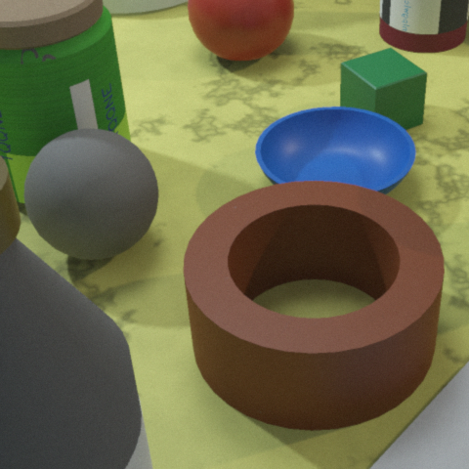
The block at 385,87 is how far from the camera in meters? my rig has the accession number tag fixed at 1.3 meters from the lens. 0.529 meters
